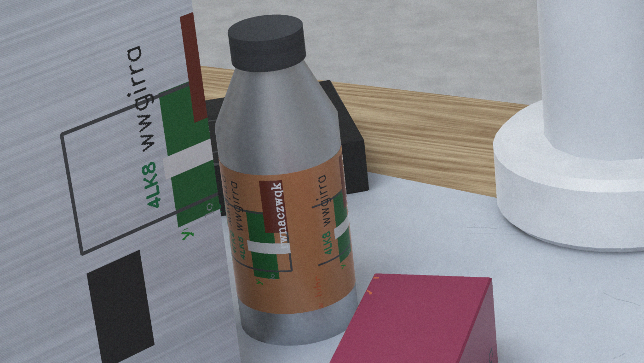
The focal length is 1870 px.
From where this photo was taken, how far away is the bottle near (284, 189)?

I'd estimate 74.4 centimeters.

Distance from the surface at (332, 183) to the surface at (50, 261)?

approx 13.9 centimeters

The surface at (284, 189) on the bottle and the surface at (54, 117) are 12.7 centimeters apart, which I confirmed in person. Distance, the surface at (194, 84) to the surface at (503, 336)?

Straight line: 17.5 centimeters.

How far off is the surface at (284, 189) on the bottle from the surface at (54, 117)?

It comes to 12.7 centimeters.

